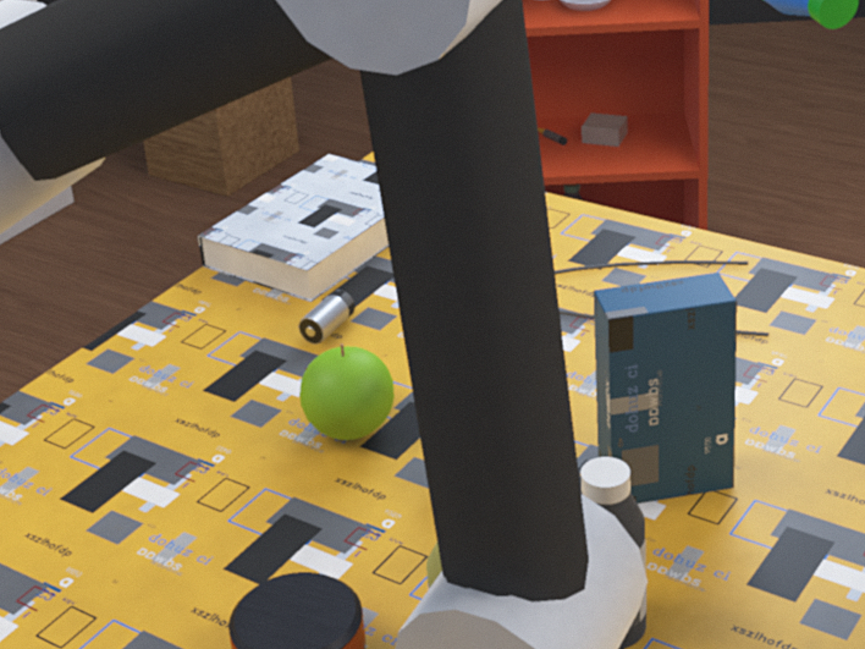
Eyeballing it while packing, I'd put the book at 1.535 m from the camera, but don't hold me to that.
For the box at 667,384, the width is 0.097 m.
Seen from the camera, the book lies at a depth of 1.491 m.
